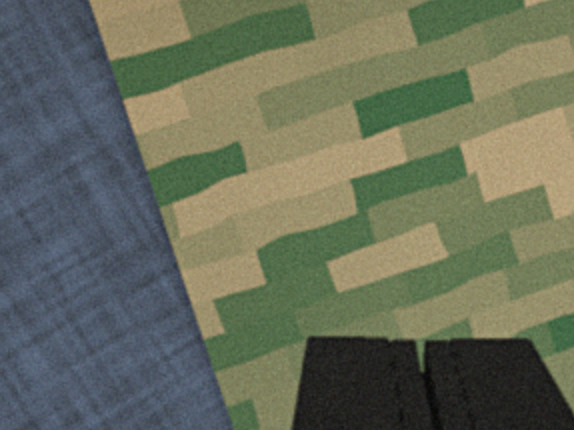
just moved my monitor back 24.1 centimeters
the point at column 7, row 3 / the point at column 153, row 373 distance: 12.5 centimeters
